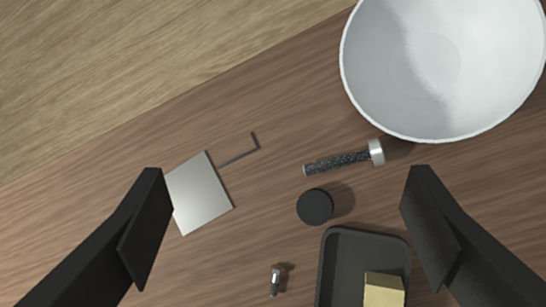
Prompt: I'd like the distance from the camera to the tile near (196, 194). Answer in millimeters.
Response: 415 mm

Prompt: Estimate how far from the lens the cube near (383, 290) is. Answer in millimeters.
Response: 312 mm

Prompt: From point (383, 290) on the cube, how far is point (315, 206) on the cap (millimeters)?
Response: 108 mm

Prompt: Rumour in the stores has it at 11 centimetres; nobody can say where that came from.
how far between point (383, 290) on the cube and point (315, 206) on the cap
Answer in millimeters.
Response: 108 mm

